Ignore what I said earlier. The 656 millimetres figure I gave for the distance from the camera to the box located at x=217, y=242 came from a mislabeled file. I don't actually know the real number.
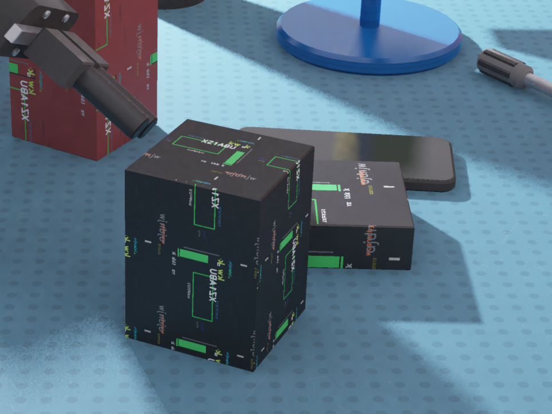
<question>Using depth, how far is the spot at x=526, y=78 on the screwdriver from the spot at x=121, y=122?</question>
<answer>Approximately 417 millimetres</answer>
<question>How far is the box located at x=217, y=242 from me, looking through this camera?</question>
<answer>Approximately 751 millimetres</answer>
